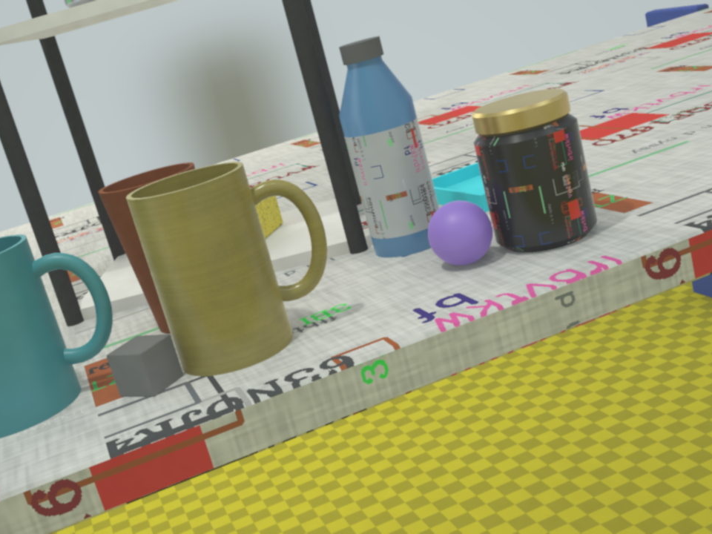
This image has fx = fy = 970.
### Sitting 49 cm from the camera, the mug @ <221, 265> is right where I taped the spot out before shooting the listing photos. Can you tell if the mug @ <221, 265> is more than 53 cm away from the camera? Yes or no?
No.

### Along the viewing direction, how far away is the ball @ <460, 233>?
56 cm.

